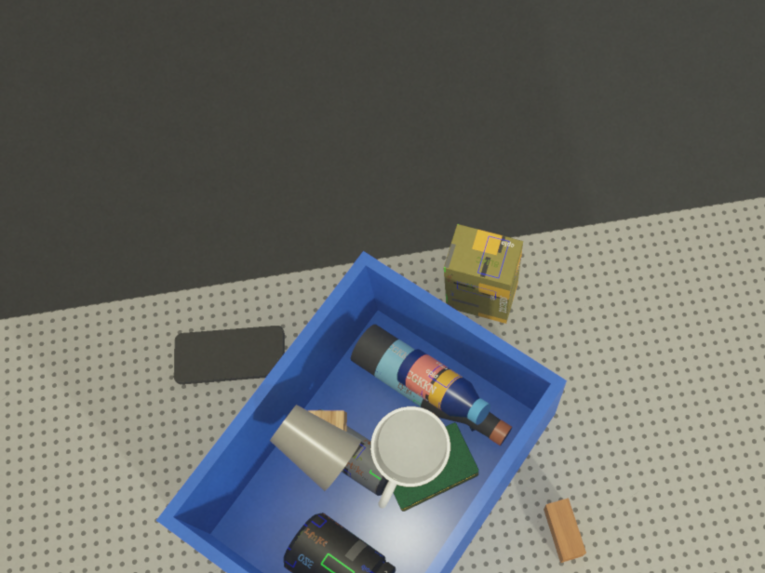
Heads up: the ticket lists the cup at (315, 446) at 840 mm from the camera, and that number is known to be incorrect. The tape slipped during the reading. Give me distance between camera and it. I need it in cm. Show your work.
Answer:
Real span ≈ 8.7 cm
Opposite edges: (284, 422), (344, 466)
Apparent span = √((344 − 284)² + (466 − 422)²) = 74 px
Focal length ≈ 970 px
Depth = focal length × real span ÷ apparent span = 970 × 8.7 ÷ 74 = 114.0 cm
